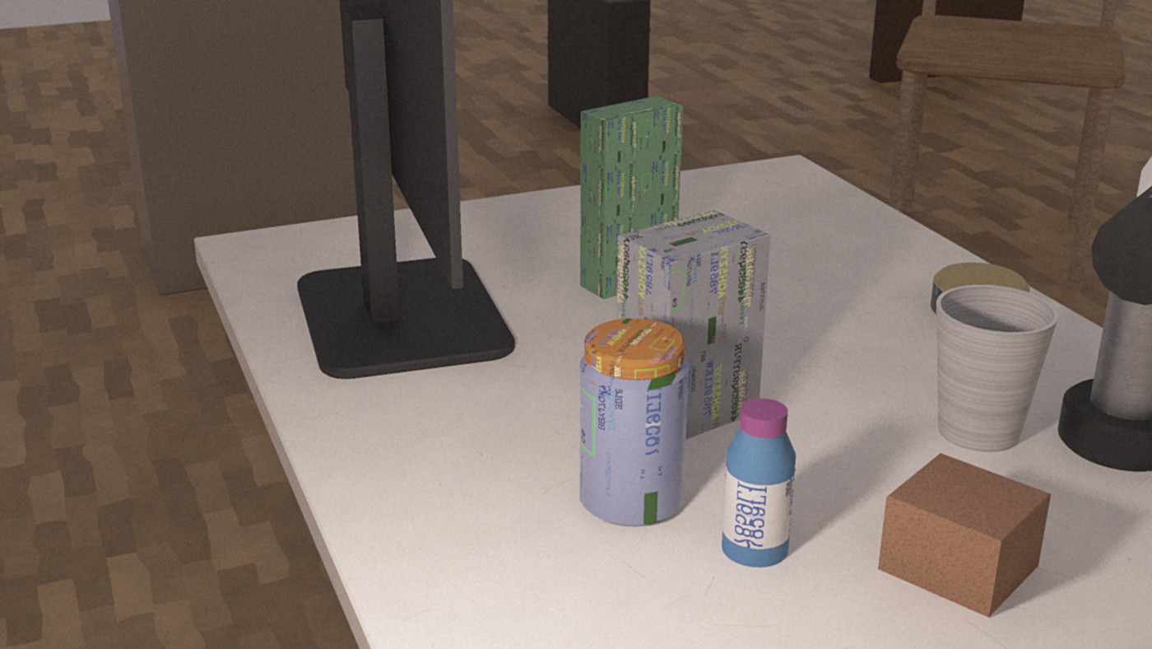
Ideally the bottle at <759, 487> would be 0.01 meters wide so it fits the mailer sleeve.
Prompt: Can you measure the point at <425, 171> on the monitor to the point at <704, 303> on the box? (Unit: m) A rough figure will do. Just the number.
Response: 0.23

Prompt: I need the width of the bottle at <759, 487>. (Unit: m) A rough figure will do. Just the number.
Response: 0.04

